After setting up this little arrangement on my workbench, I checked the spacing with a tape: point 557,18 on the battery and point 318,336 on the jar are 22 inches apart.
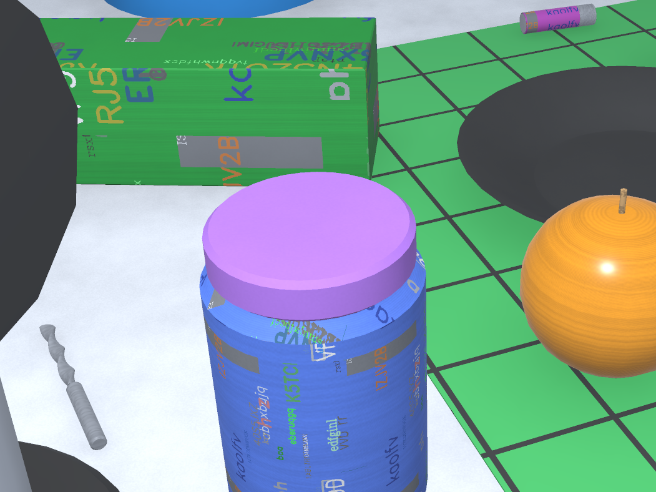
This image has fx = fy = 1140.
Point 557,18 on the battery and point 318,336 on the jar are 22 inches apart.
